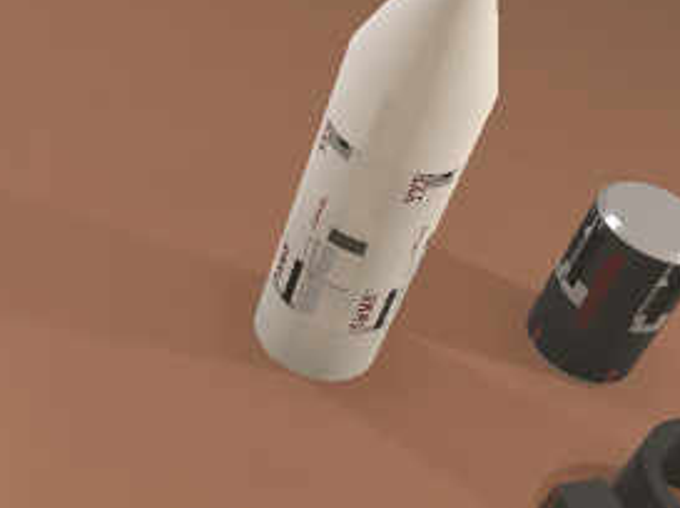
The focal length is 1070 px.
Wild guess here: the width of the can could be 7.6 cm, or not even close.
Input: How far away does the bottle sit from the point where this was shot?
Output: 49.9 cm
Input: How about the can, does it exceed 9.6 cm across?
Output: No
